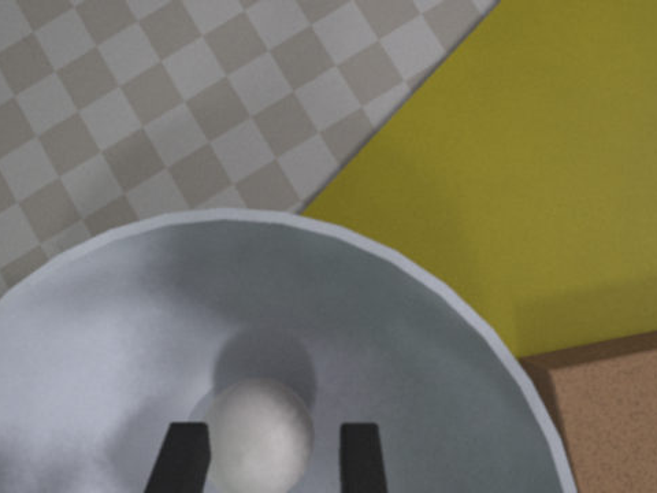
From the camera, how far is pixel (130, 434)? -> approximately 18.4 centimeters
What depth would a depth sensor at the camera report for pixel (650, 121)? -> approximately 19.4 centimeters
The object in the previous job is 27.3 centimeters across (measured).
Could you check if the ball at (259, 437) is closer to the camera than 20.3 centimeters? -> yes
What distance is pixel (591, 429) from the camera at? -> approximately 15.9 centimeters
